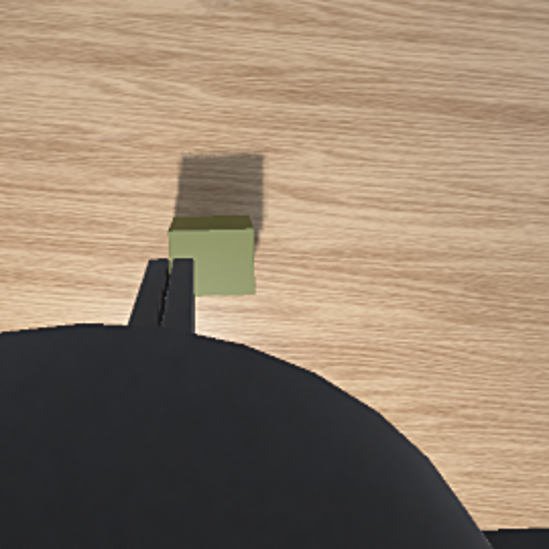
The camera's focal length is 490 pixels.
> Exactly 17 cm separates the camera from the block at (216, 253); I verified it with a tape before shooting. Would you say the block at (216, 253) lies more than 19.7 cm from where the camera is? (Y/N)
N
